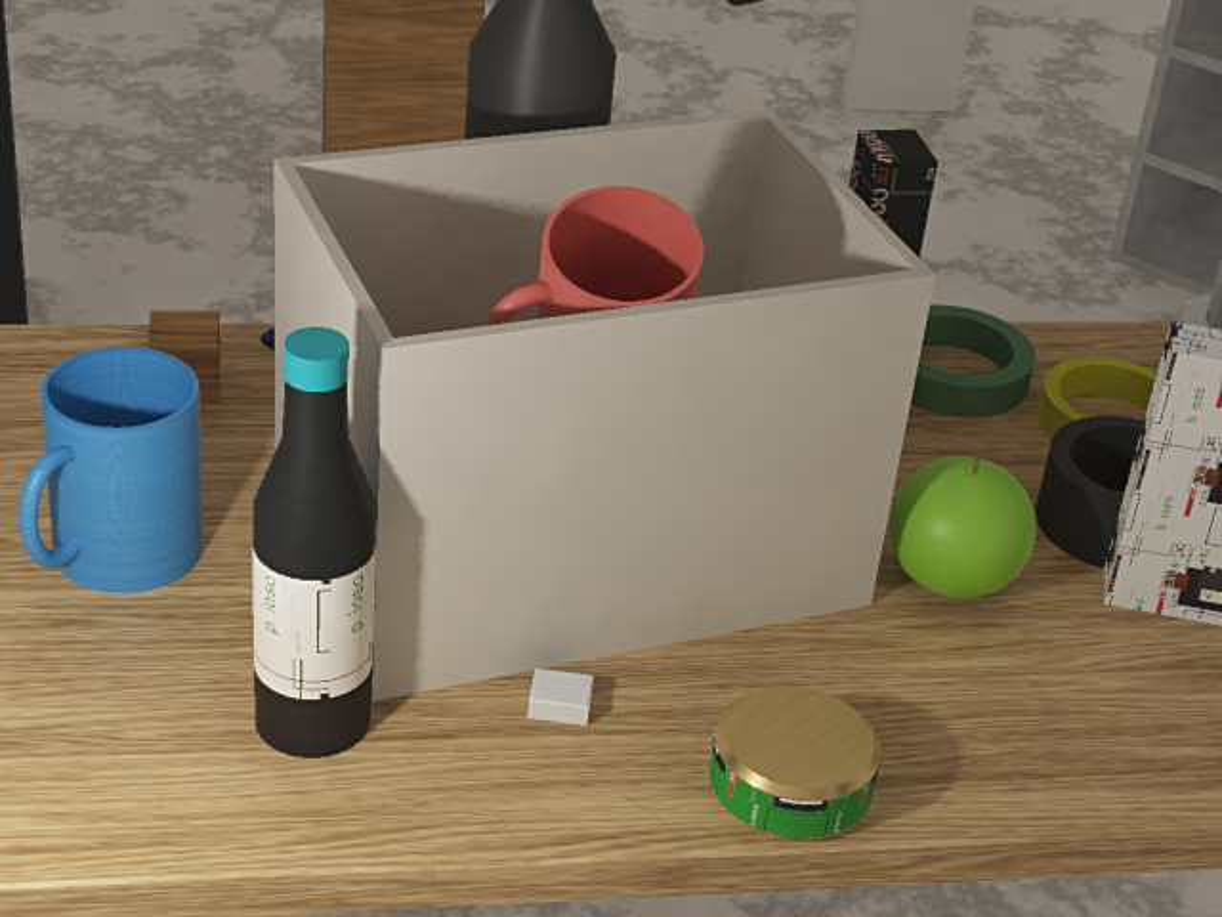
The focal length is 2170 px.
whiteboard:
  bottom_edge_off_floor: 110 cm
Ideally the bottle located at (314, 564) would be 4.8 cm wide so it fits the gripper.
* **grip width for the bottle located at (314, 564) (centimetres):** 5.9
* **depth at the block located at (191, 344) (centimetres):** 134.4
